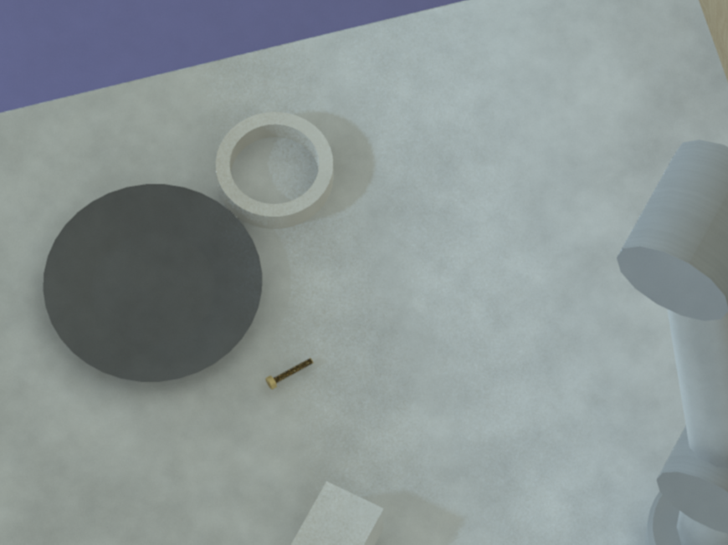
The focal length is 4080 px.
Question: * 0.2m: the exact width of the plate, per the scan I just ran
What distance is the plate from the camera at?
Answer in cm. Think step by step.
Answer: Physical span ≈ 20.0 cm (your figure)
Edges: (43, 282), (261, 282)
Span in pixels = 261 − 43 = 218 px
Distance from the camera = focal length × physical span / span in pixels = 4080 × 20.0 / 218 = 374.3 cm
